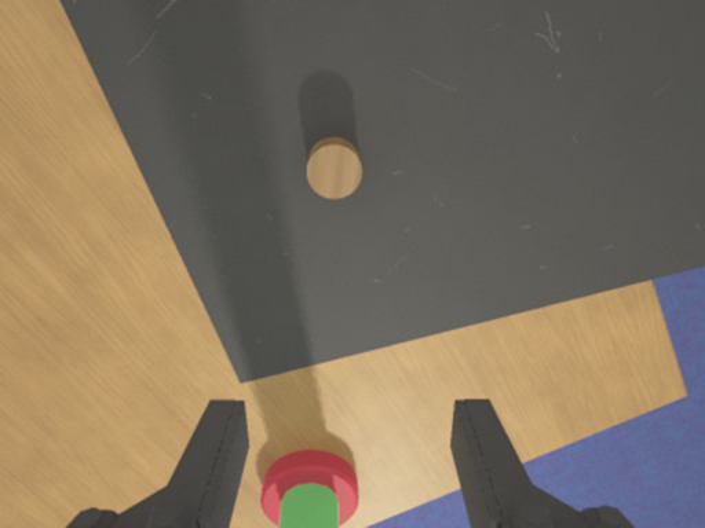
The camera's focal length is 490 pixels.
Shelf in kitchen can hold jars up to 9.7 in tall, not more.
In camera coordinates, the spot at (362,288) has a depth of 14.9 in.
